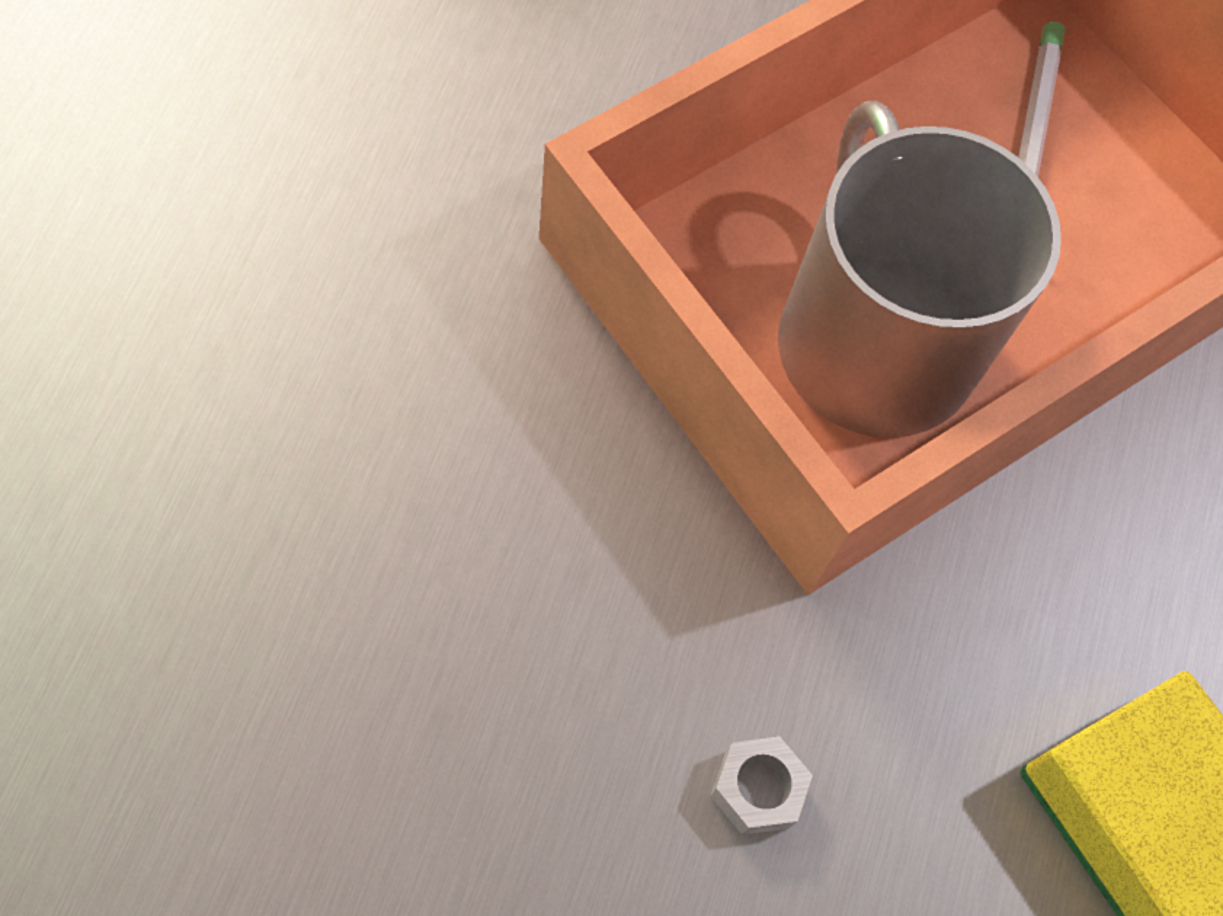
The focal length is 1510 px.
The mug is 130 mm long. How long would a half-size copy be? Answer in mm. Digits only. 65
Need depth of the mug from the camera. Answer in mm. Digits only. 661
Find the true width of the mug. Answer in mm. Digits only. 84
